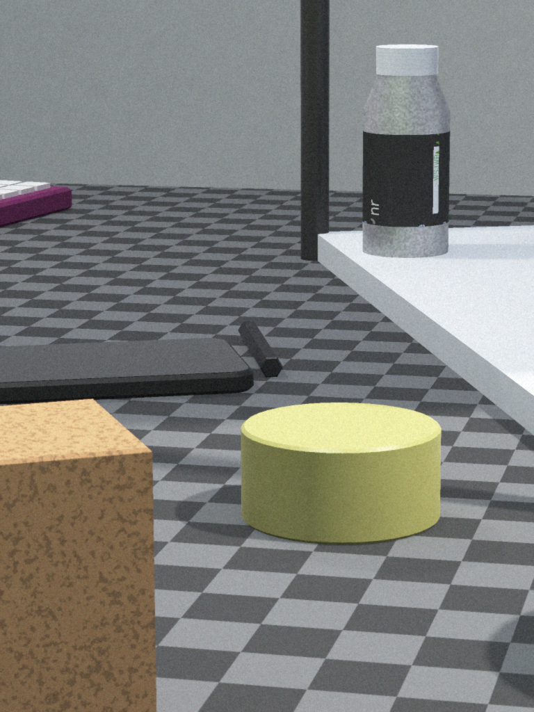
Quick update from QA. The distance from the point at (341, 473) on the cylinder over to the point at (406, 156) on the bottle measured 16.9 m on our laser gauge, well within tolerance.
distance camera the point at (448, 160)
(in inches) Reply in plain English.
The depth is 40.1 inches.

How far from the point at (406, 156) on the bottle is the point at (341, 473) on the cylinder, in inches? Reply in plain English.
It looks closer to 16.9 inches, so I'd double-check that 16.9 m.

